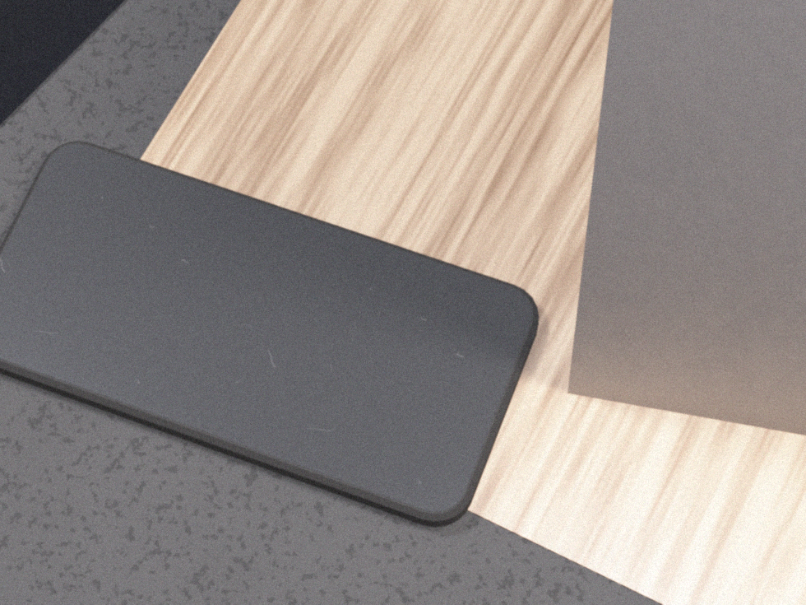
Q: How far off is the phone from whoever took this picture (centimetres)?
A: 57.4 cm
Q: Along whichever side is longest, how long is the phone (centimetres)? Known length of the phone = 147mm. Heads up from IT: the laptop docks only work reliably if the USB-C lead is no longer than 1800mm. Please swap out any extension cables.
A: 14.7 cm
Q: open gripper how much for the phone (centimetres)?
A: 7.1 cm
